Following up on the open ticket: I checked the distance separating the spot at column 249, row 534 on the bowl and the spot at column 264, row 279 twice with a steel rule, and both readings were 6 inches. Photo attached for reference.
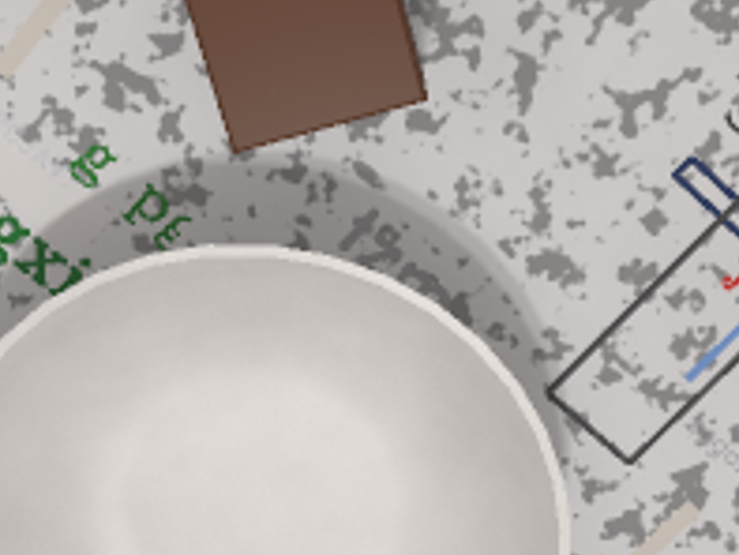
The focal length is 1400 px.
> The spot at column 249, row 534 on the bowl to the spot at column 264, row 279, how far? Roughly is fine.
6 inches
